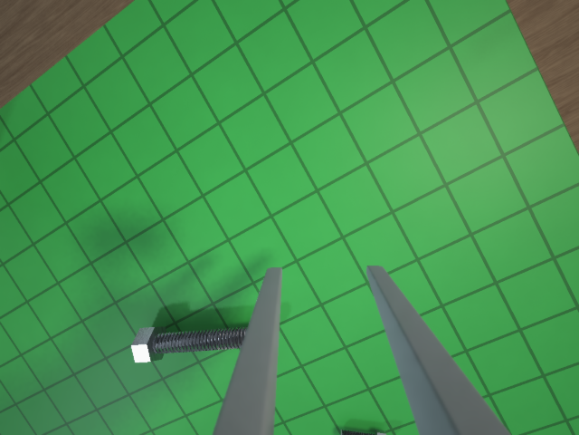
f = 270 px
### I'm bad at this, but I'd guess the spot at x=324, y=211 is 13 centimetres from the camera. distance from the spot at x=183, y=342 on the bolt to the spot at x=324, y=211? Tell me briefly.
Around 15 centimetres.

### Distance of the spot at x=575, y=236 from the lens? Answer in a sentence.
The depth is 18 centimetres.

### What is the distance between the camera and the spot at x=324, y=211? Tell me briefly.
Maybe 20 centimetres.

